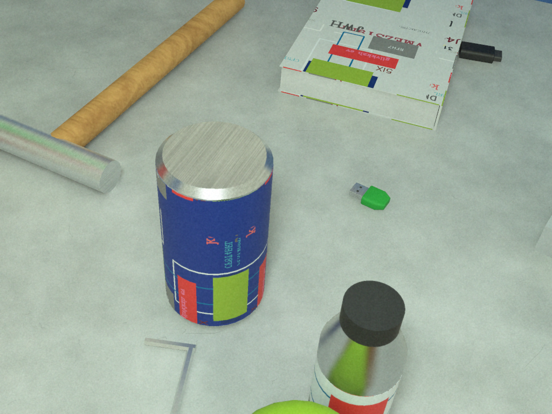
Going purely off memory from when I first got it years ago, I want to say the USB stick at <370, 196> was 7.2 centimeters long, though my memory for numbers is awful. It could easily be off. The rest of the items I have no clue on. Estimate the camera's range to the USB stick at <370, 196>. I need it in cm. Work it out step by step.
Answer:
True size ≈ 3.1 cm
Edge pixels: (351, 188), (387, 204)
Size in pixels = √((387 - 351)² + (204 - 188)²) = 39 px
Focal length ≈ 690 px
Distance from the camera = focal length × true size / size in pixels = 690 × 3.1 / 39 = 54.8 cm
